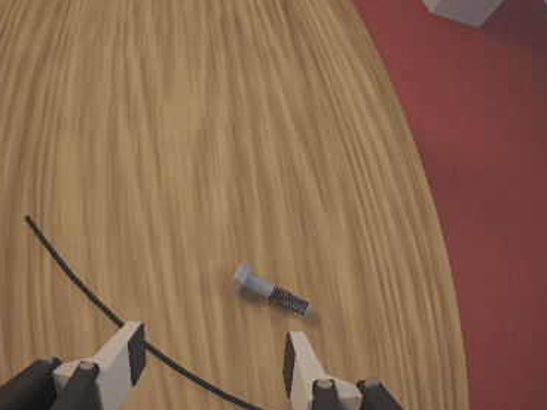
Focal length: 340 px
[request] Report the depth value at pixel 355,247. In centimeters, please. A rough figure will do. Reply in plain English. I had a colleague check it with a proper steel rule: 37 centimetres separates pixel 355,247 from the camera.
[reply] It's 37 centimetres away.
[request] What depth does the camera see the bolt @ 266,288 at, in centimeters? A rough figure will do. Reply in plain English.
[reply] 31 centimetres.
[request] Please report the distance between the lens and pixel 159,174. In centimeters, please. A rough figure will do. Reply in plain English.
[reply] The depth is 34 centimetres.
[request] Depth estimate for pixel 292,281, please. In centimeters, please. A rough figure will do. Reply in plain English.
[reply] The depth is 34 centimetres.
